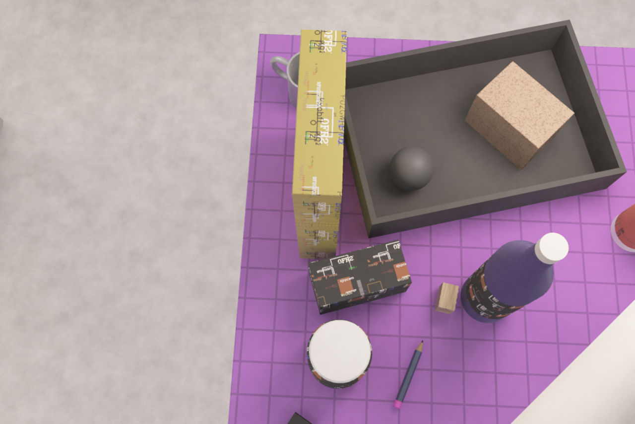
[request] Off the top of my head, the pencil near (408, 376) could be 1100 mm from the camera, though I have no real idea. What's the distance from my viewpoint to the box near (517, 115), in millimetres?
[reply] ~980 mm
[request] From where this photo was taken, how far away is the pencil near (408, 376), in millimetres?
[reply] ~949 mm
